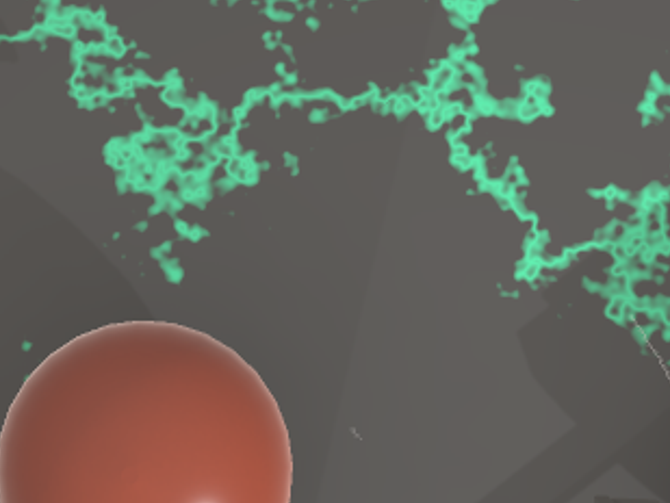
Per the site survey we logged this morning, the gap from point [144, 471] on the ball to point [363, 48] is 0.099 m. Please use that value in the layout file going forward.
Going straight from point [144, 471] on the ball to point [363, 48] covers 0.099 m.
